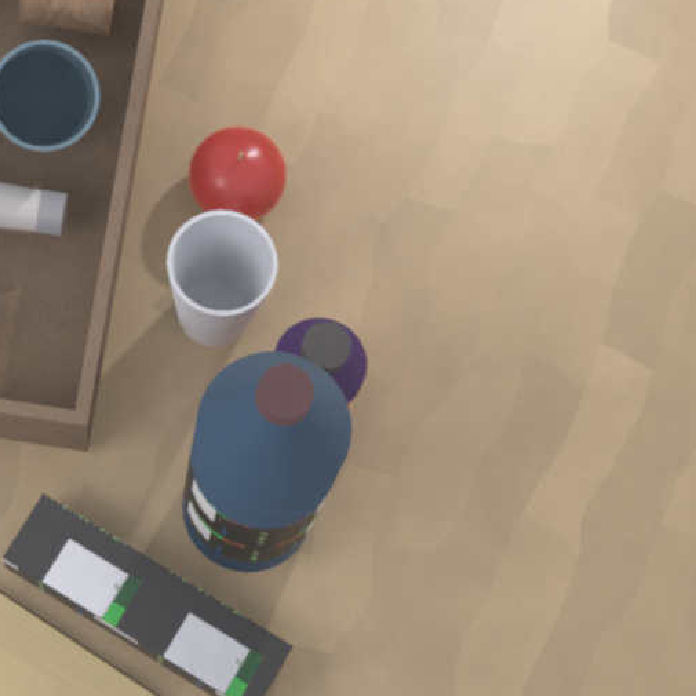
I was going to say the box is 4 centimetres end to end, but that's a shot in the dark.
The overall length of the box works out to 18.9 centimetres.
